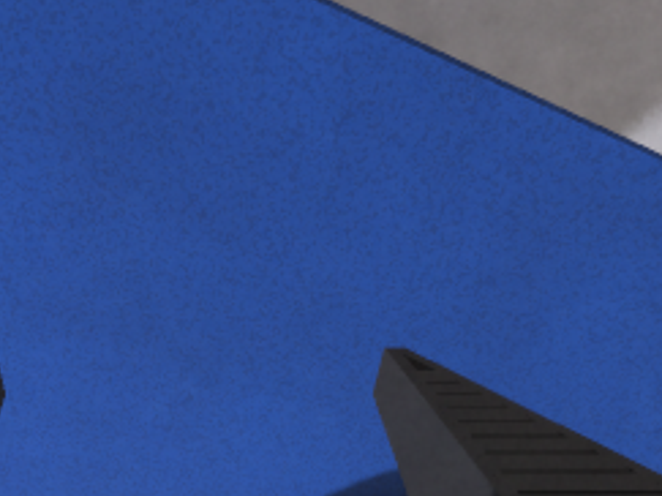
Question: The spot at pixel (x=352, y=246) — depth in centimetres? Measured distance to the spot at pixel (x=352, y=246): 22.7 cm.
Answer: That's 22.7 cm.

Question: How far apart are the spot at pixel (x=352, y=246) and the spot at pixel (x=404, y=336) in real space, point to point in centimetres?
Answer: Straight line: 5.6 cm.

